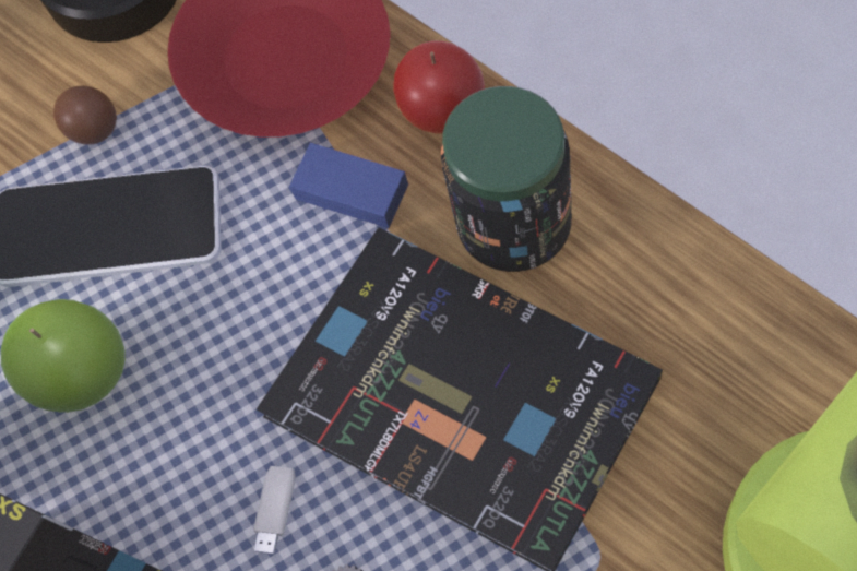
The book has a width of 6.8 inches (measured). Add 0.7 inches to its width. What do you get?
7.5 inches

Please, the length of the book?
9.9 inches

